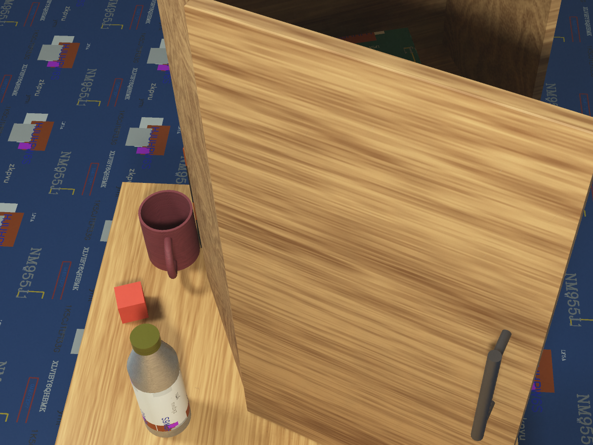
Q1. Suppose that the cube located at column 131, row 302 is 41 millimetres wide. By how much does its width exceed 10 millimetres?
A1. That comes to 31 millimetres.

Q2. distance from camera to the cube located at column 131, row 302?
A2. The camera is 1452 millimetres from the cube located at column 131, row 302.

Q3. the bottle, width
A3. 63 millimetres

